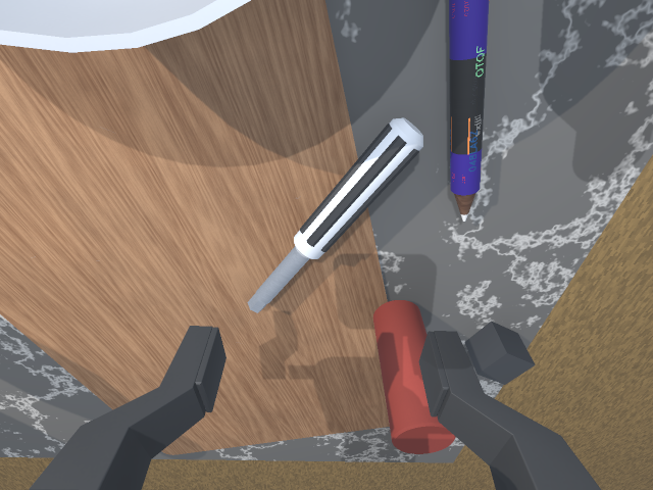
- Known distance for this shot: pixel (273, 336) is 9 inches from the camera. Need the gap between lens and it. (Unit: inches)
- 9 inches
